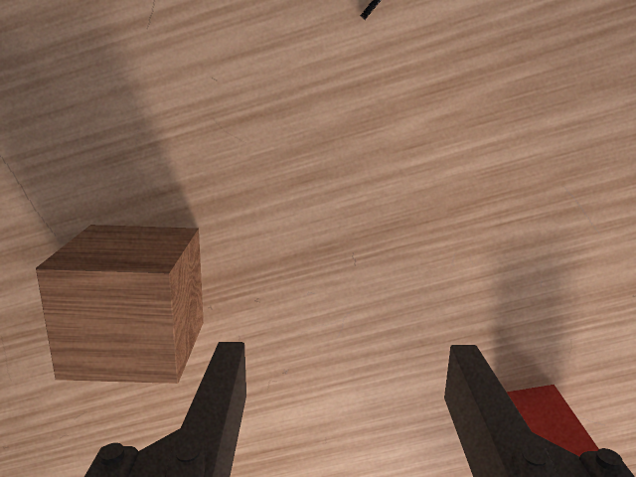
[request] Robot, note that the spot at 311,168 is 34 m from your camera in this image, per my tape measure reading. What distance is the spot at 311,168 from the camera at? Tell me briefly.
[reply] 34 m can't be right. It looks like about 0.219 m.
